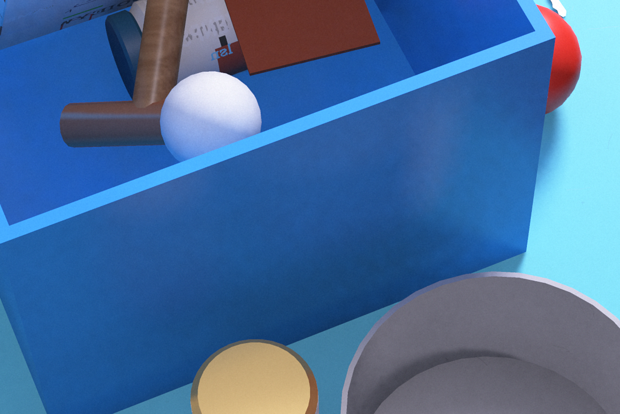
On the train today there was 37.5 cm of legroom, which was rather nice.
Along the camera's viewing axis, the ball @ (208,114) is 114.7 cm out.
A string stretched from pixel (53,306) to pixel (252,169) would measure 12.9 cm.
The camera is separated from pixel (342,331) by 123.2 cm.
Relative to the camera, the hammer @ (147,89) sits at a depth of 123.2 cm.
